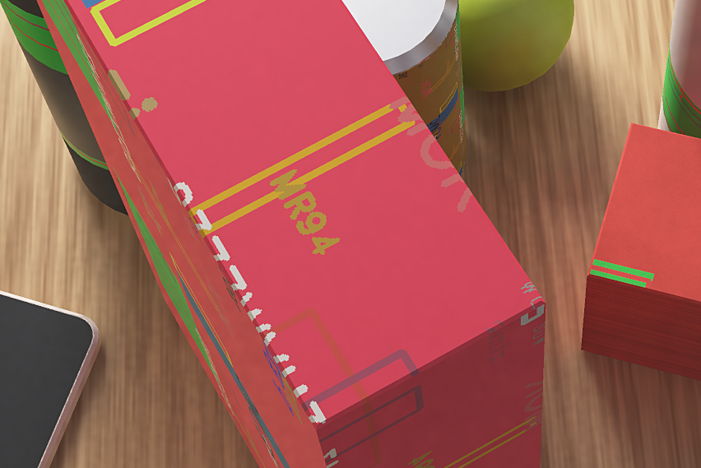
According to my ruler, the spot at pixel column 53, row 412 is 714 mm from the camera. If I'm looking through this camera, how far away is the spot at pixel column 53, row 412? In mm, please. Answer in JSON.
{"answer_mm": 714}
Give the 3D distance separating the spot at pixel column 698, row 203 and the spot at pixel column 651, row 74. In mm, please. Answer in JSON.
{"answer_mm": 120}
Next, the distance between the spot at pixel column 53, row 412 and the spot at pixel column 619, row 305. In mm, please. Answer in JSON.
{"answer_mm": 222}
